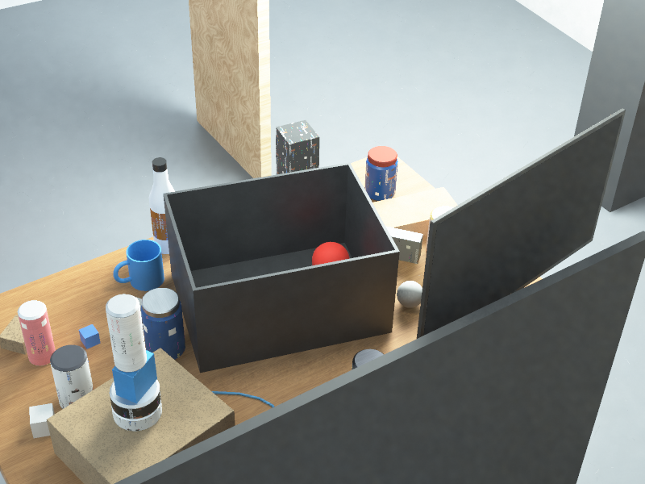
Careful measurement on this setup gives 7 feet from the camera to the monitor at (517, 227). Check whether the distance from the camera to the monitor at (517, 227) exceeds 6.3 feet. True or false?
true
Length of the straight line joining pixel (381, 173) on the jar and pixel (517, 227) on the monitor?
It comes to 2 feet.
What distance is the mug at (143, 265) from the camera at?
The depth is 7.8 feet.
